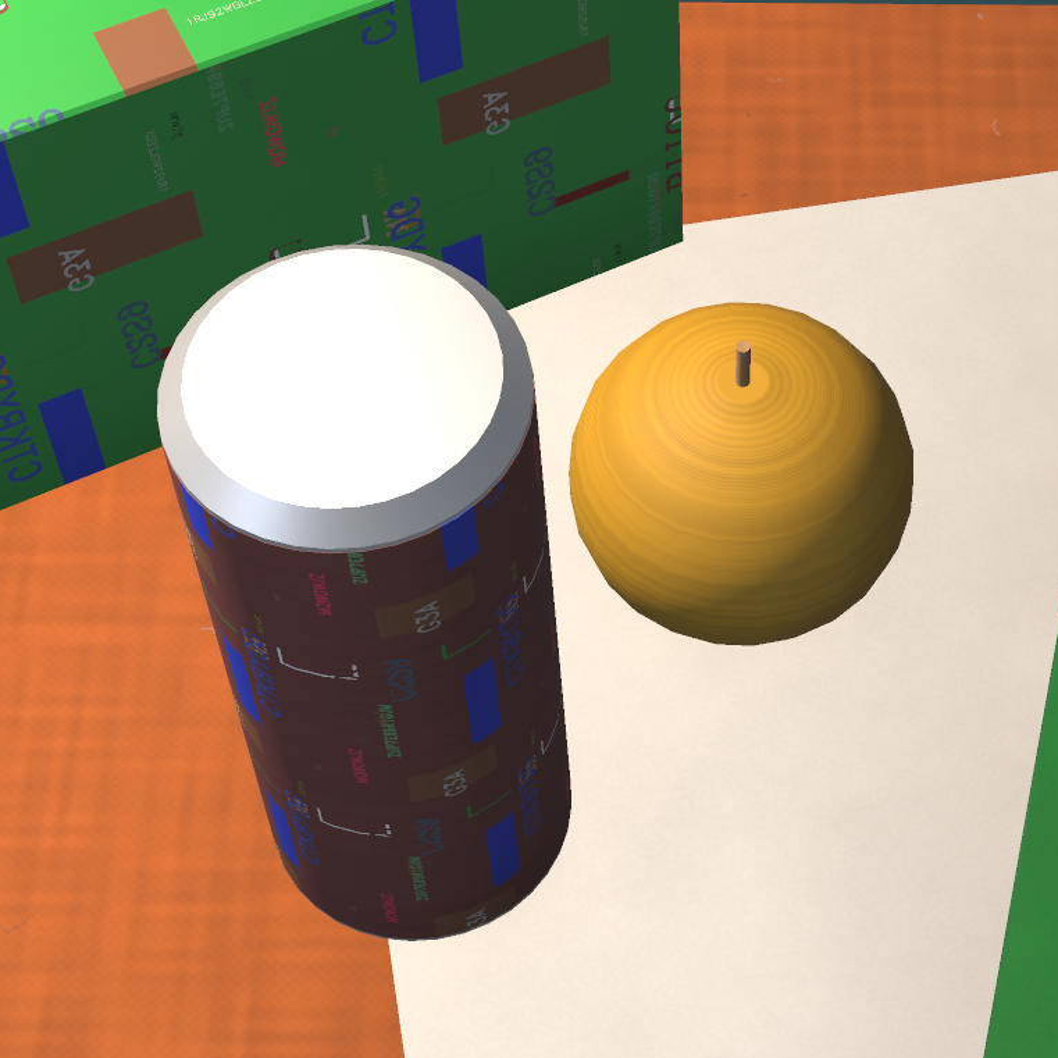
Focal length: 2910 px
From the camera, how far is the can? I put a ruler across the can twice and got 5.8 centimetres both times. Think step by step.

Physical span ≈ 5.8 cm (from the question)
Endpoints: (217, 639), (548, 545)
Span in pixels = √((548 - 217)² + (639 - 545)²) = 344 px
Depth = focal length × physical span / span in pixels = 2910 × 5.8 / 344 = 49.1 cm
